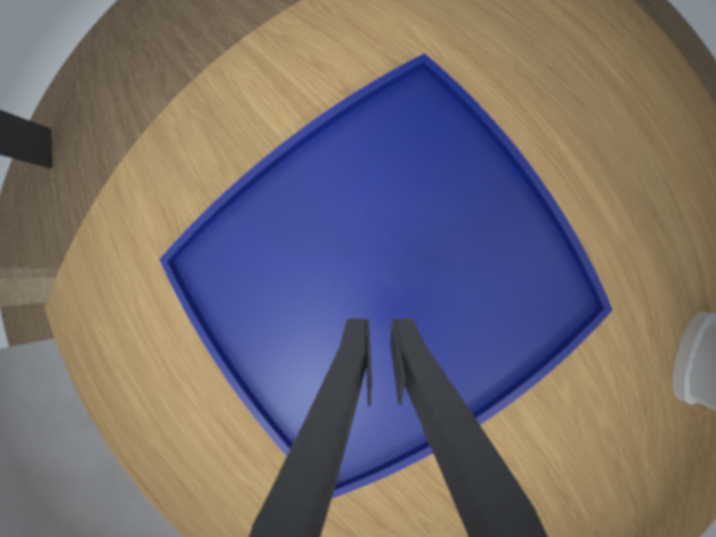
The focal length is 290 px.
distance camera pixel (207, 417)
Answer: About 183 mm
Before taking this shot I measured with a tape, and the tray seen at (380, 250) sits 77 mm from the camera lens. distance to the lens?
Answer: 77 mm
